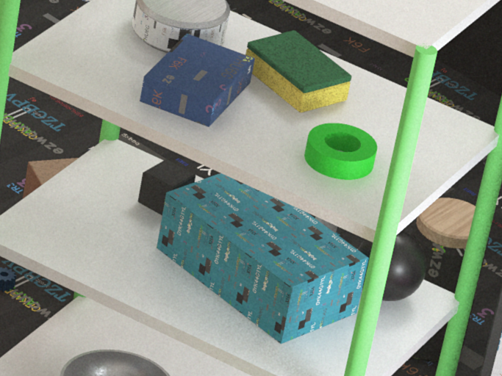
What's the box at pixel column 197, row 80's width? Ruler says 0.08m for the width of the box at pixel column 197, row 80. 0.08m.
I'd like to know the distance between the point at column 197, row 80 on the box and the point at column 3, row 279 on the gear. 0.5m.
